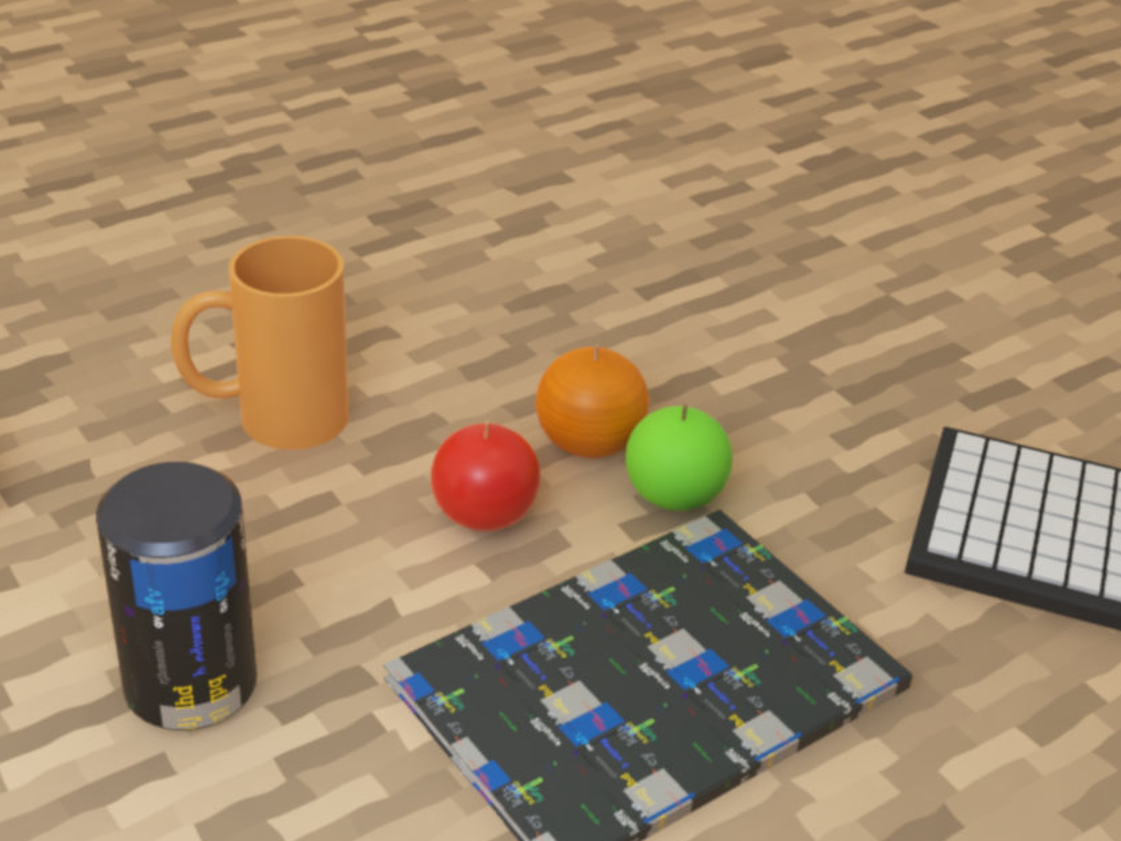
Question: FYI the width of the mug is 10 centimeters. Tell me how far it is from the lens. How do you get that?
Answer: Real size = 10.0 cm (from the question)
Edges: (171, 346), (344, 340)
Size in the image = sqrt((344 - 171)**2 + (346 - 340)**2) = 173 px
Focal length ~ 1640 px
Distance = focal length * real size / size in the image = 1640 * 10.0 / 173 = 94.8 cm
